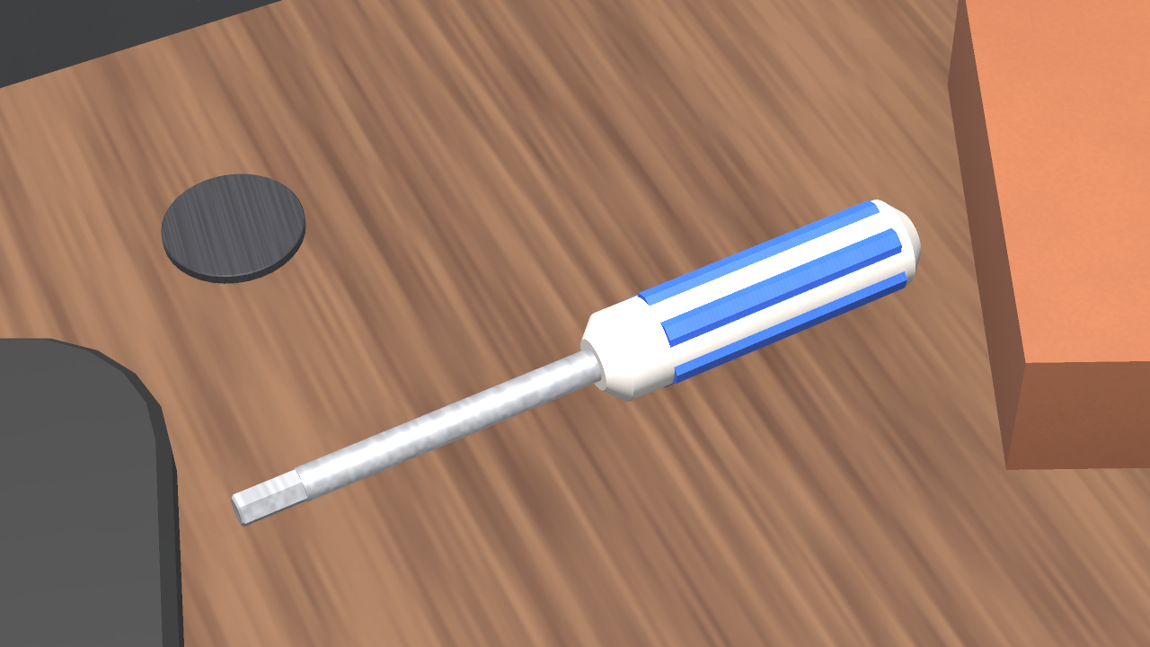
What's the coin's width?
~0.9 inches
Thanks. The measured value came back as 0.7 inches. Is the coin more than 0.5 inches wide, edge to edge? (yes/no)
yes
